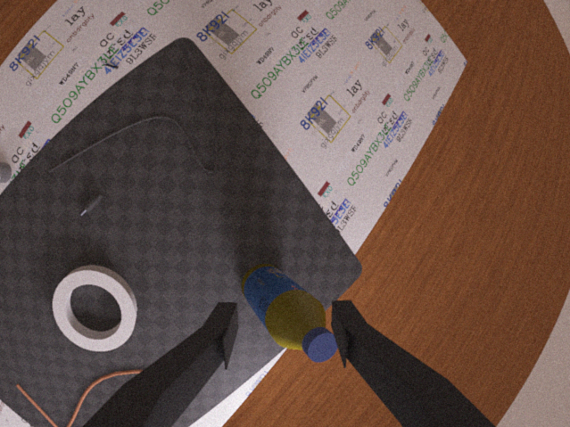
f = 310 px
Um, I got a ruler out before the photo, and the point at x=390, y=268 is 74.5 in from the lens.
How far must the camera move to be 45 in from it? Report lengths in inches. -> 29.5
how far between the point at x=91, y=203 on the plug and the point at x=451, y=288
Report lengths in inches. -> 96.1
